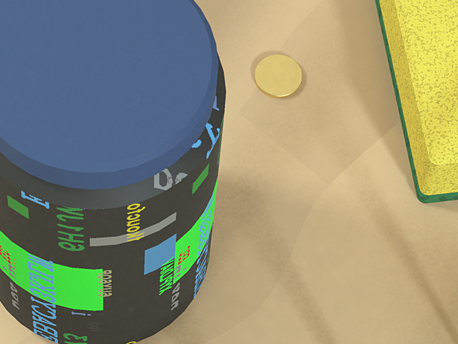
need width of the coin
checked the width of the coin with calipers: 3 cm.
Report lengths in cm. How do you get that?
Real span = 3.0 cm (from the question)
There's nothing to calculate: the width is 3.0 cm.
